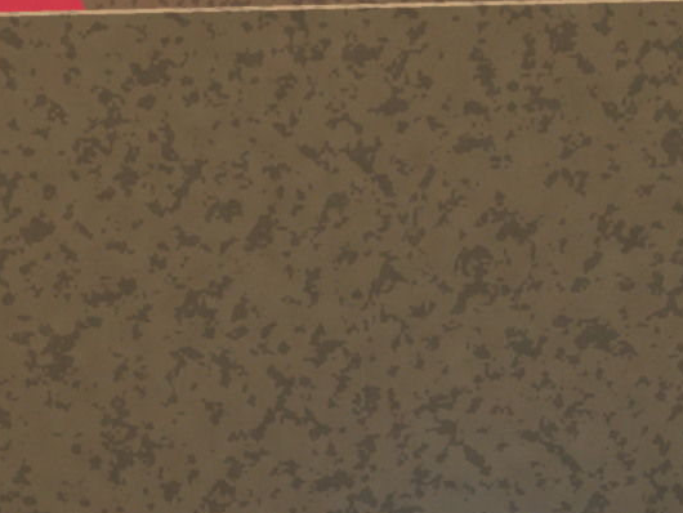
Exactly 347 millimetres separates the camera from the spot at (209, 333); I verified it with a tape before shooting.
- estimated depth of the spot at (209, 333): 347 millimetres
